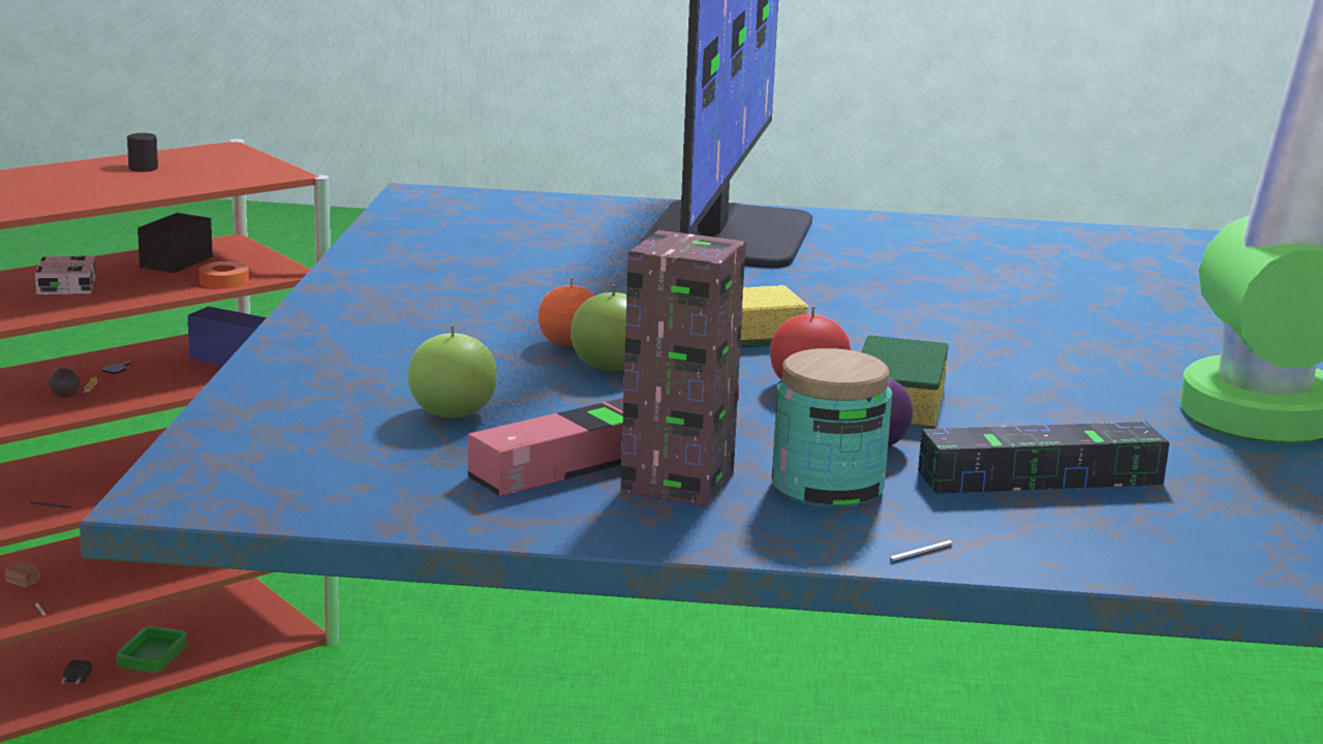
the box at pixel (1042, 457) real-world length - 0.2 metres.
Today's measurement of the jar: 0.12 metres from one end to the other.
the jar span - 0.12 metres.
